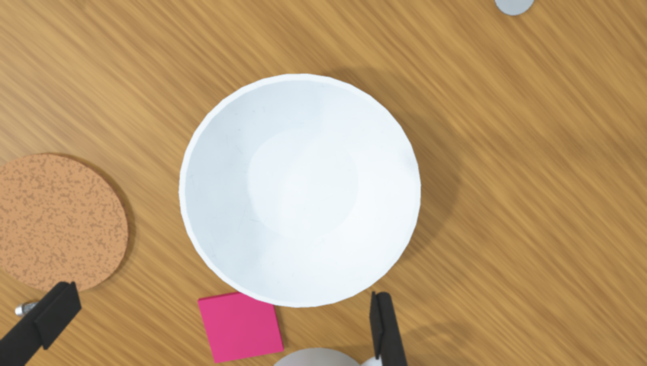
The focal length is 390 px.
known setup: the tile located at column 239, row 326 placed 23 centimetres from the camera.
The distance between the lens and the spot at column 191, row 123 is 21 centimetres.
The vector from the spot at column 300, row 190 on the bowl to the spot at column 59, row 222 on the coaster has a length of 13 centimetres.
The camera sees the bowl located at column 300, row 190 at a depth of 21 centimetres.
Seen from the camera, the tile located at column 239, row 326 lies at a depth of 23 centimetres.
